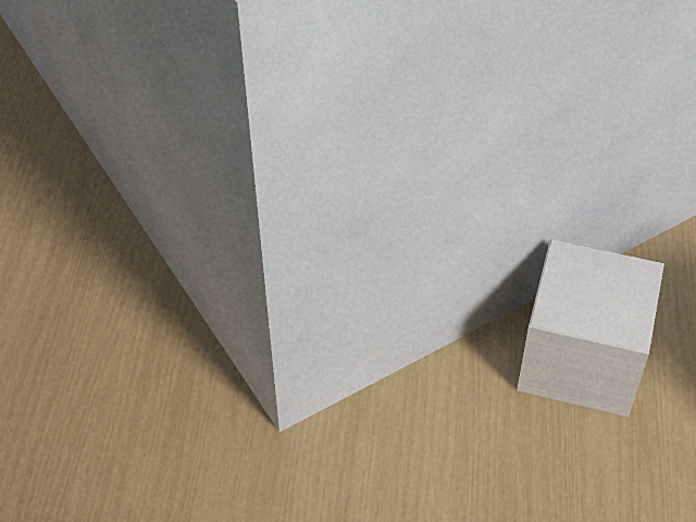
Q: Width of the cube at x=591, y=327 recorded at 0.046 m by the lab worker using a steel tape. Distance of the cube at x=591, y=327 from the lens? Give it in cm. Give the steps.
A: Actual size ≈ 4.6 cm (from the question)
Opposite edges: (531, 313), (650, 341)
Apparent size = √((650 − 531)² + (341 − 313)²) = 122 px
Focal length ≈ 1210 px
Depth = focal length × actual size ÷ apparent size = 1210 × 4.6 ÷ 122 = 45.6 cm
